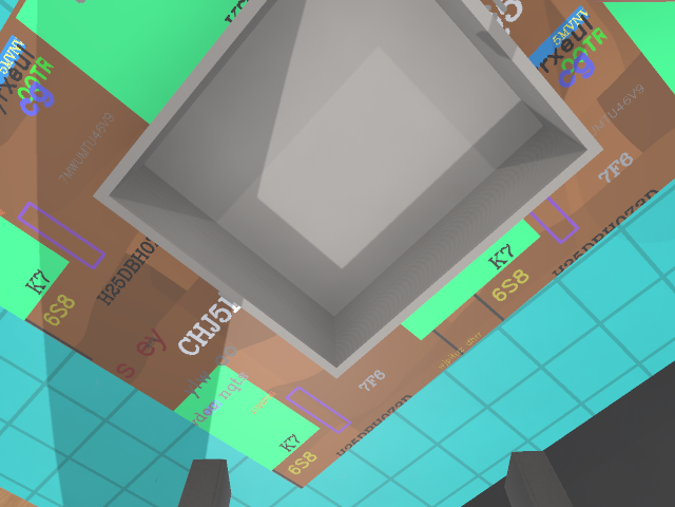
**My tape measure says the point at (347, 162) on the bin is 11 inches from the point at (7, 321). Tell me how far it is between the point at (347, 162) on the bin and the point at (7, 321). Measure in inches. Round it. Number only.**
11

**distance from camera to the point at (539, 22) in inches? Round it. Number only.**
12

